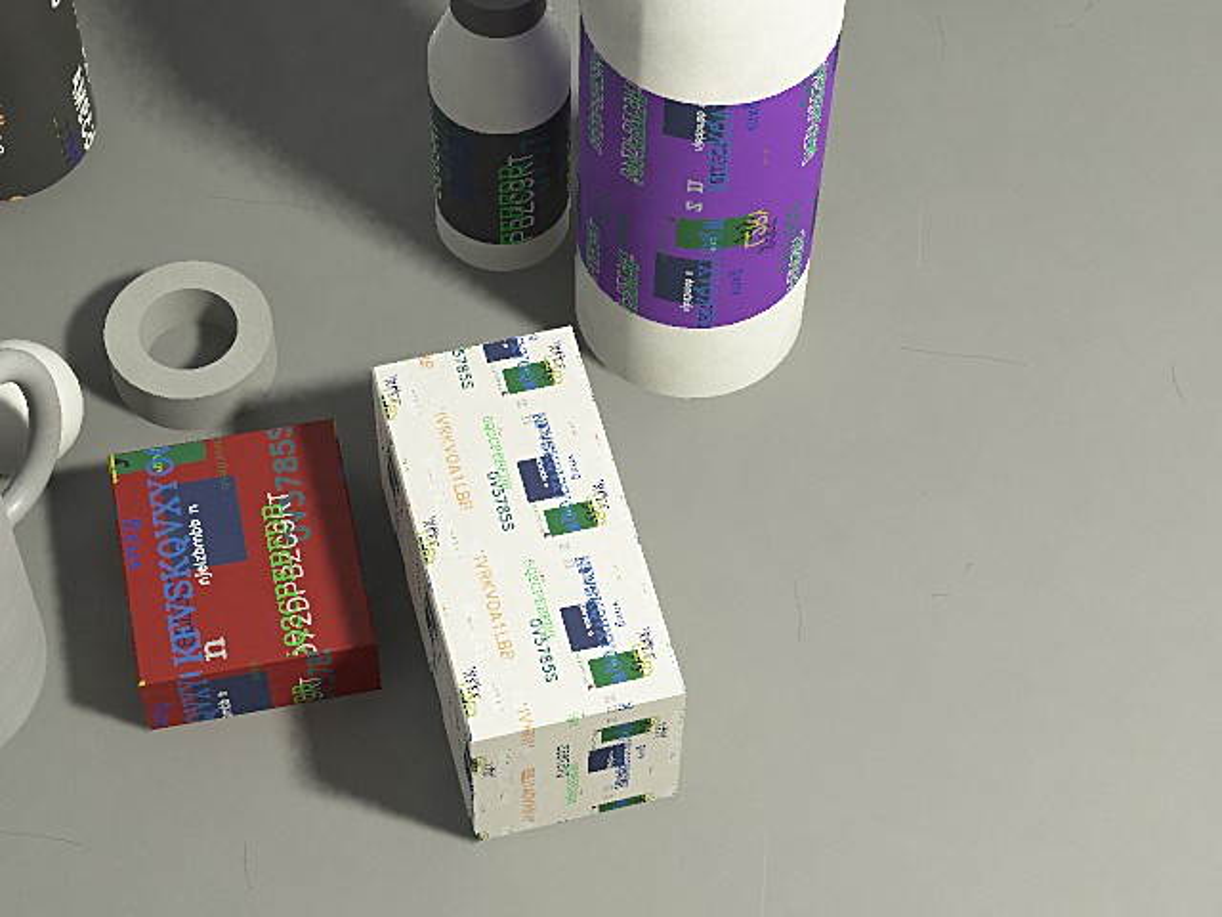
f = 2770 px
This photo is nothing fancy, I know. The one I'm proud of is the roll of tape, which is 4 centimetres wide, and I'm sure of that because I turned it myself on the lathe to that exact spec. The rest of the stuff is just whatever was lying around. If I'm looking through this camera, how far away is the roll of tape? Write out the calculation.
True size ≈ 4.0 cm (given)
Edge pixels: (109, 363), (271, 327)
Apparent size = √((271 - 109)² + (363 - 327)²) = 166 px
Depth = focal length · true size / apparent size = 2770 · 4.0 / 166 = 66.7 cm
